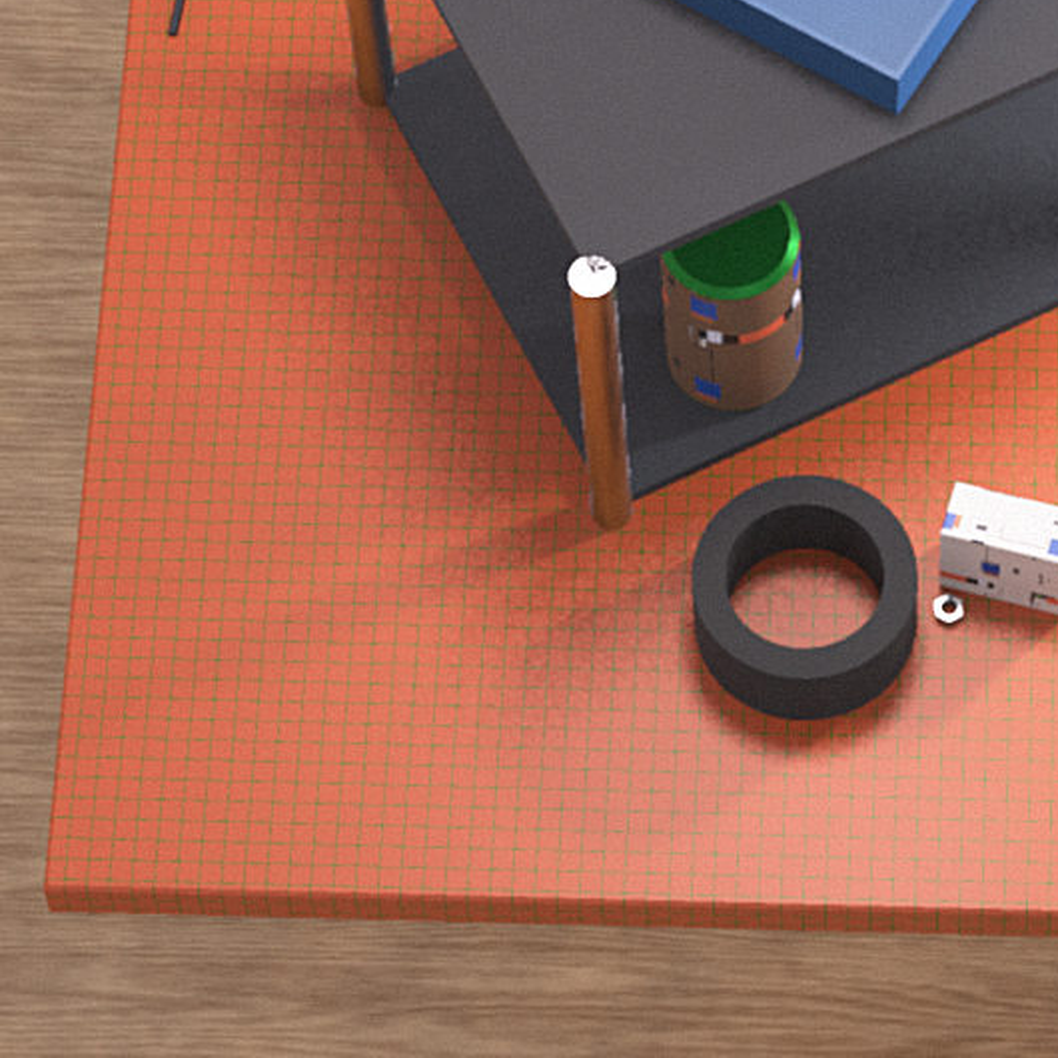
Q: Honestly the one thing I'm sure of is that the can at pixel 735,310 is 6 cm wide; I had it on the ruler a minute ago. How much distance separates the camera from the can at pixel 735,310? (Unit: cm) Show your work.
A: Real size ~ 6.0 cm, as given
Edge pixels: (666, 311), (799, 303)
Apparent size = sqrt((799 - 666)**2 + (311 - 303)**2) = 133 px
Focal length ~ 6280 px
Distance = focal length * real size / apparent size = 6280 * 6.0 / 133 = 283.3 cm
